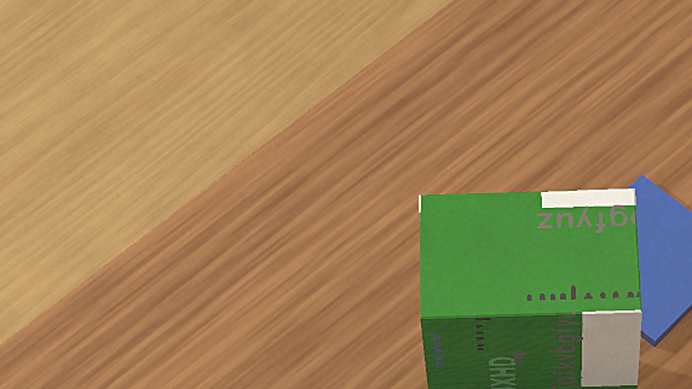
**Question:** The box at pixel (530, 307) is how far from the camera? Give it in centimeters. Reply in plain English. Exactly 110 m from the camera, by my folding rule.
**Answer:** It looks closer to 109.7 centimetres, so I'd double-check that 110 m.

